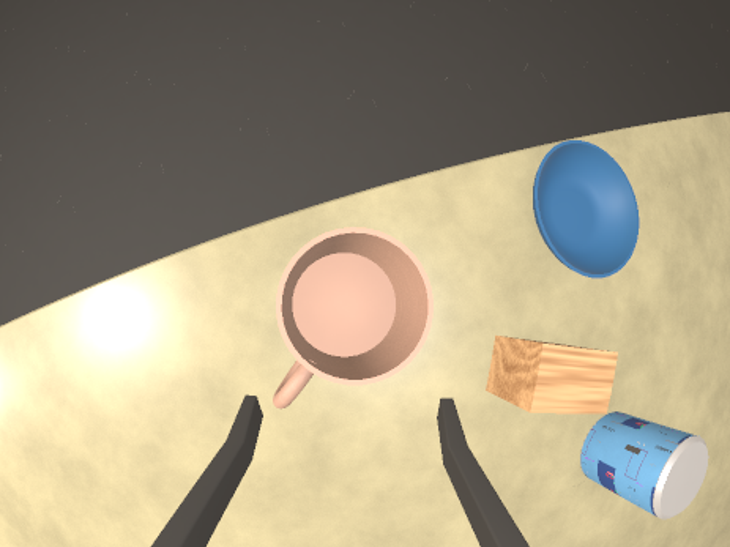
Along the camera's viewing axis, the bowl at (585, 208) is 31.8 cm out.
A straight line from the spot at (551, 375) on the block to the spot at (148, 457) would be 31.3 cm long.
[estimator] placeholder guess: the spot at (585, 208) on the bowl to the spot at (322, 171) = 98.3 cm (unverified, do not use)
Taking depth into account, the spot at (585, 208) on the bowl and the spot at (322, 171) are 93.1 cm apart.
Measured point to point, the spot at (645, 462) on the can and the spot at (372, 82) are 126.6 cm apart.
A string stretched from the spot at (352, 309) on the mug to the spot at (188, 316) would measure 12.6 cm.
